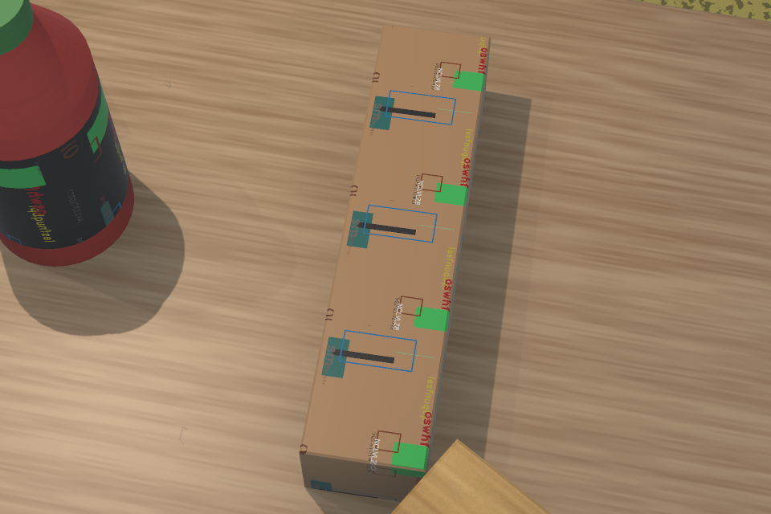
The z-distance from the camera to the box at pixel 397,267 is 52.3 centimeters.
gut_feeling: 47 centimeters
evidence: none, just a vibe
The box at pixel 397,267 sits 52.3 centimeters from the camera.
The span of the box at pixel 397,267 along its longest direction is 19 centimeters.
